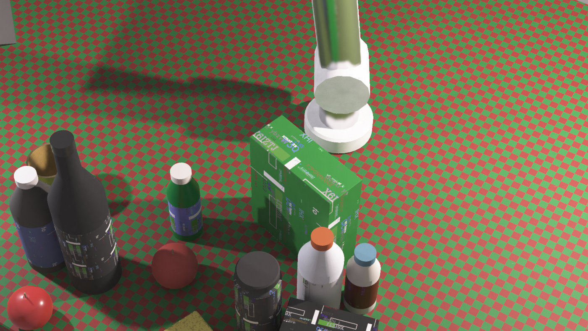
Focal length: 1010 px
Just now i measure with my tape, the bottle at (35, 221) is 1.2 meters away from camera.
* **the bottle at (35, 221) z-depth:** 1.2 meters
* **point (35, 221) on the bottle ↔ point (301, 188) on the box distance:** 0.3 meters
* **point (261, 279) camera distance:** 1.1 meters
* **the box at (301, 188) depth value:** 1.2 meters
